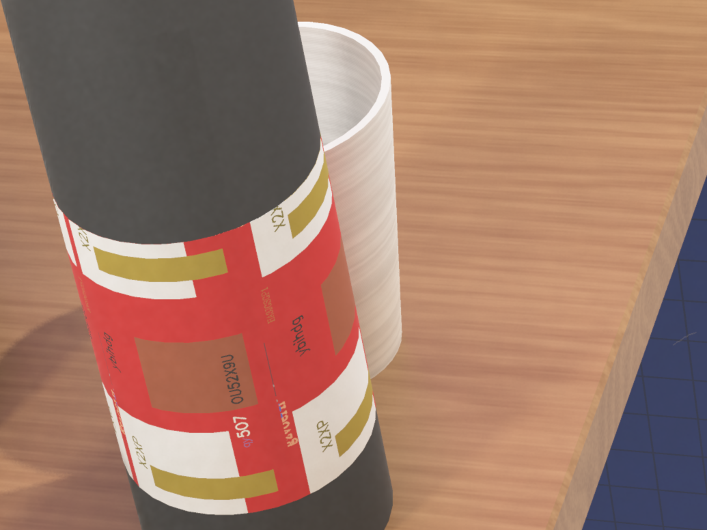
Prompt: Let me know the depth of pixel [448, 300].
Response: around 126 cm

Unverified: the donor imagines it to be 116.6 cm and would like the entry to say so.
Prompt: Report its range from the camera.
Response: around 126 cm

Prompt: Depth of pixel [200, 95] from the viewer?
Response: around 102.5 cm

